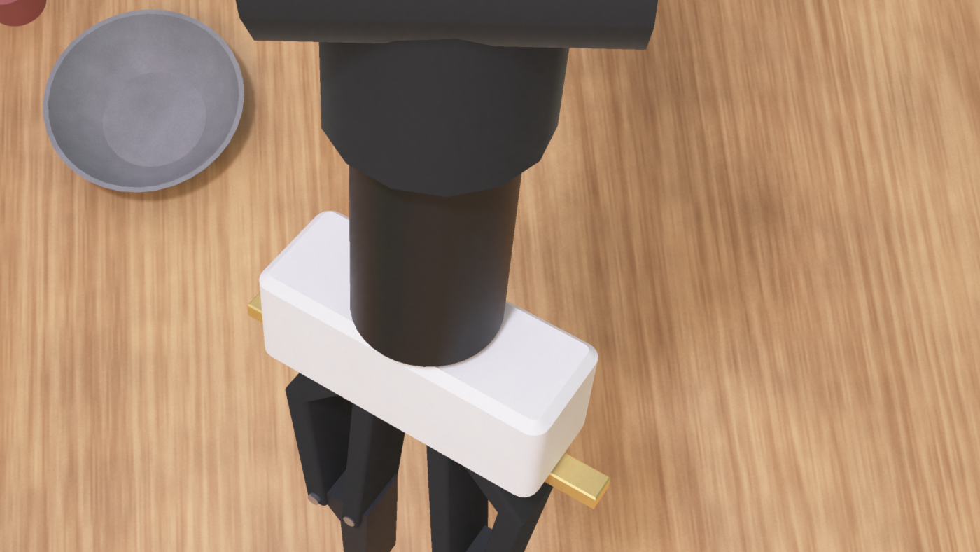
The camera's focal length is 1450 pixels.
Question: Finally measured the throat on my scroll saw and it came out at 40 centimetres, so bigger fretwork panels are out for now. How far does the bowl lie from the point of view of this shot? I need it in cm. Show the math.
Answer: True span ≈ 11.7 cm
Opposite edges: (52, 146), (234, 55)
Span in pixels = √((234 − 52)² + (146 − 55)²) = 203 px
Distance = focal length × true span ÷ span in pixels = 1450 × 11.7 ÷ 203 = 83.6 cm
